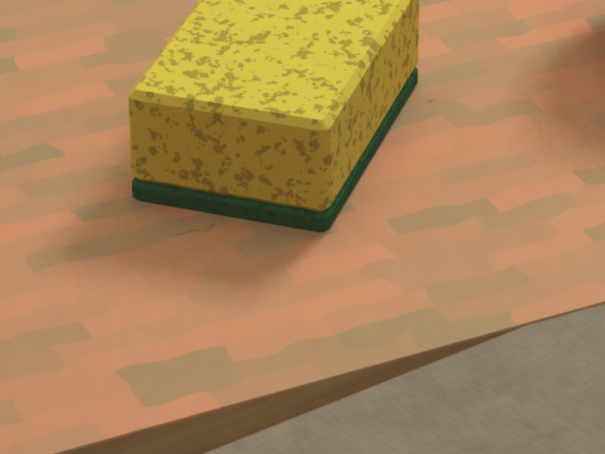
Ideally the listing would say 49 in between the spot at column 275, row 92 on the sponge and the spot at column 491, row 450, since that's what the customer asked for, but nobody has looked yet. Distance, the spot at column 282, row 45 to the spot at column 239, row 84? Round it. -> Approximately 1 in
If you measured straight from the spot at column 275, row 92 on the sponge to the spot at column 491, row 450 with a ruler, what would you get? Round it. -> Approximately 52 in
